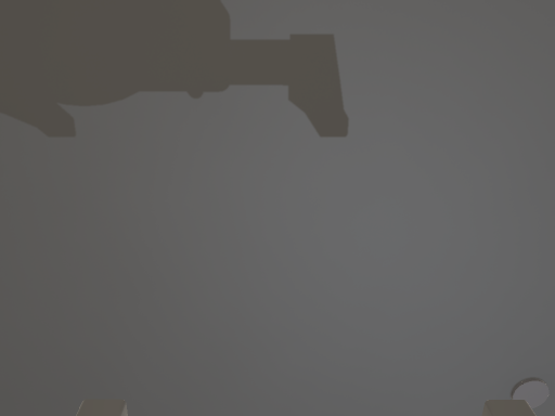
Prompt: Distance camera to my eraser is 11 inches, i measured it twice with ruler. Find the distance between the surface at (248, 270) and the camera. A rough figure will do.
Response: Roughly 9 inches.

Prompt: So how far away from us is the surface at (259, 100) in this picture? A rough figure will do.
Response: 8 inches or so.

